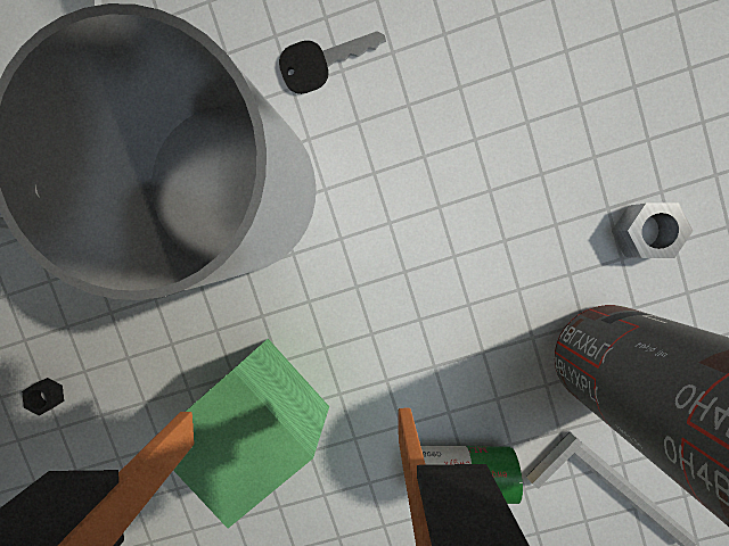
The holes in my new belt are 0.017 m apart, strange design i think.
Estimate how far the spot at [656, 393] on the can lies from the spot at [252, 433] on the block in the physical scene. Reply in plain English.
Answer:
About 0.15 m.
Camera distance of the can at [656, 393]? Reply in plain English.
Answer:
It's about 0.129 m away.
